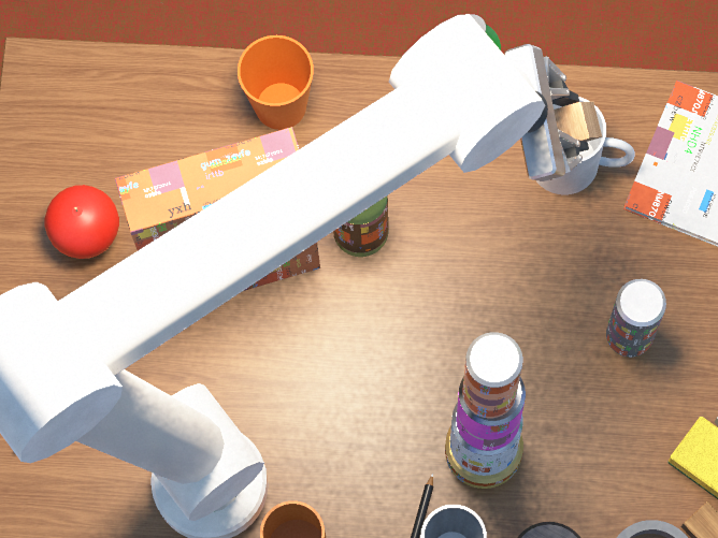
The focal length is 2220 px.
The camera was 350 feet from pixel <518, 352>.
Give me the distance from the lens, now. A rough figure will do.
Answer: I think there's been a mix-up: it looks like 7 feet, not 350 feet.
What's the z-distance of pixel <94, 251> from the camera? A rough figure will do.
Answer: 8 feet
